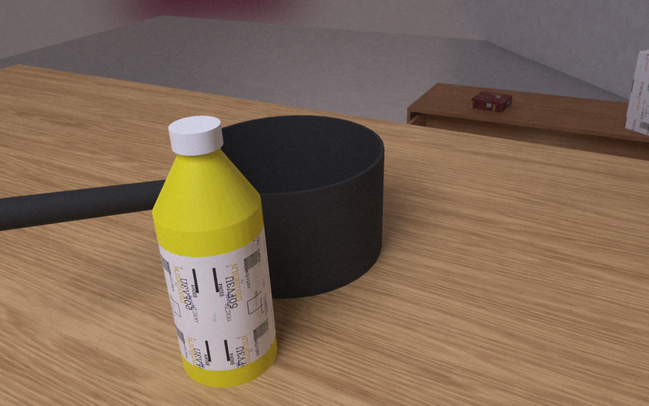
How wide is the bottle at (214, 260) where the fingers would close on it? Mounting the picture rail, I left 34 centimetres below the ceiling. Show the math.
Distance: about 37.2 cm
Edge pixels: (161, 261), (265, 240)
Apparent size = sqrt((265 - 161)^2 + (261 - 240)^2) = 106 px
Focal length: about 600 px
True size = distance * apparent size / focal length = 37.2 * 106 / 600 = 6.6 cm
